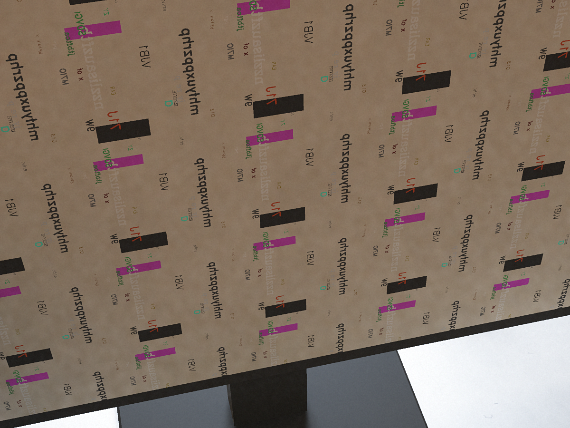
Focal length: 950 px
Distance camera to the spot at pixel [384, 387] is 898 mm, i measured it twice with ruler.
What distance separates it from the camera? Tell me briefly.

It's 898 mm, as stated.

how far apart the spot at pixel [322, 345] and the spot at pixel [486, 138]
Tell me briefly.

Straight line: 232 mm.

